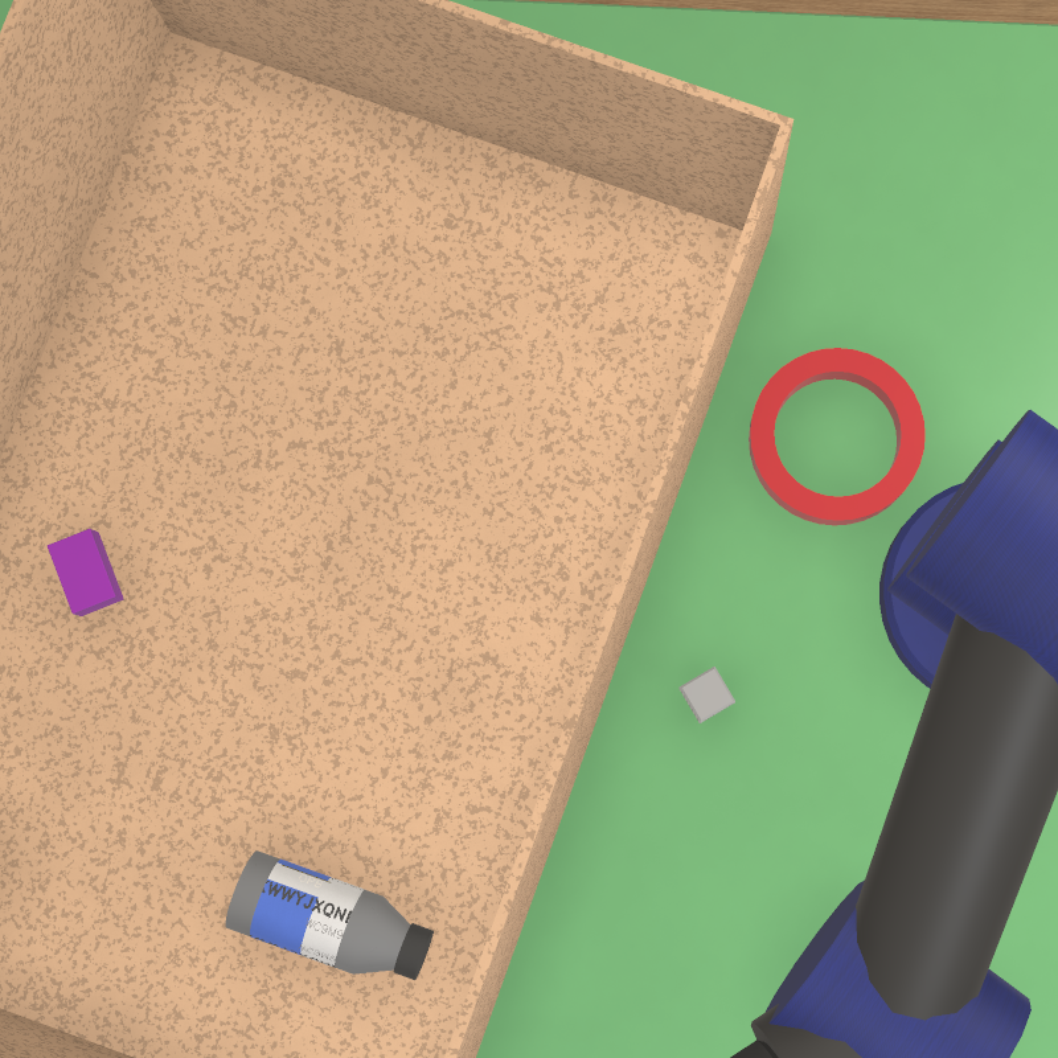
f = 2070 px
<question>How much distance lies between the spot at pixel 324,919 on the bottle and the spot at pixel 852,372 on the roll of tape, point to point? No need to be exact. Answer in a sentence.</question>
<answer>I get 45 cm.</answer>
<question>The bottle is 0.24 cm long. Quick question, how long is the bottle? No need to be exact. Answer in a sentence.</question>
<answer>Roughly 11 cm. The 0.24 cm figure must have the wrong number or unit.</answer>
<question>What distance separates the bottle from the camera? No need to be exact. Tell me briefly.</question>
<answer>Looks like 118 cm.</answer>
